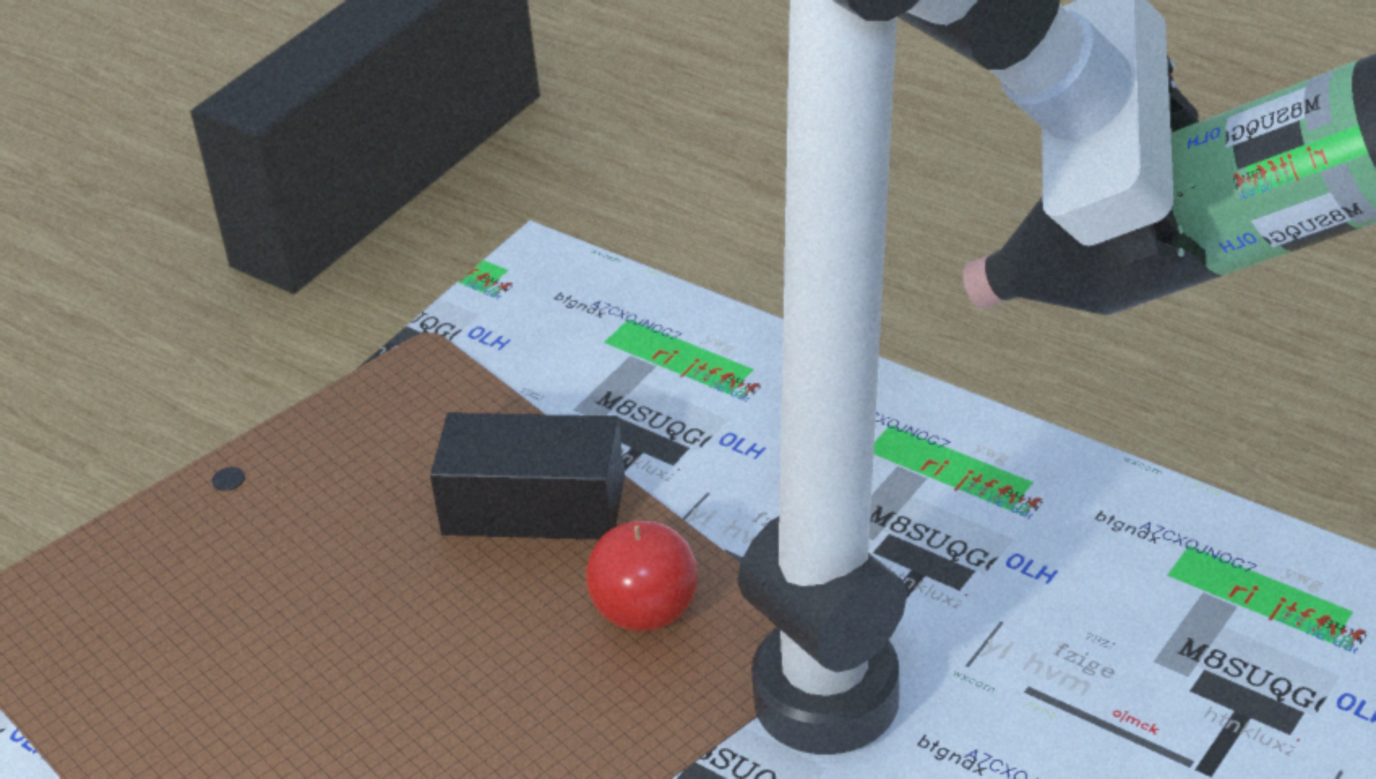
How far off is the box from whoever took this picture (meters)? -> approximately 1.45 m
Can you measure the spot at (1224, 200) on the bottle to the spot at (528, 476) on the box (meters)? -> approximately 0.46 m
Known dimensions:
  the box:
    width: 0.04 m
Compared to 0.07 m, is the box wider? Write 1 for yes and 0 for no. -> 0
